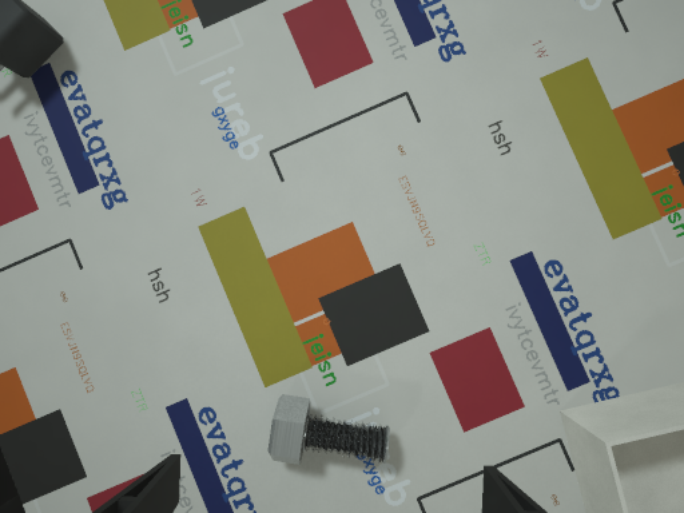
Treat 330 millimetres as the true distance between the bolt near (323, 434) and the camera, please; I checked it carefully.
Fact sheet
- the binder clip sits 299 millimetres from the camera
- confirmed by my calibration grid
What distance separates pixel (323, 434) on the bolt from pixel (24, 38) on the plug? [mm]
346 millimetres

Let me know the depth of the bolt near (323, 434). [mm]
330 millimetres

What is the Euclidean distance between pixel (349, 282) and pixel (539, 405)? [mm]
164 millimetres

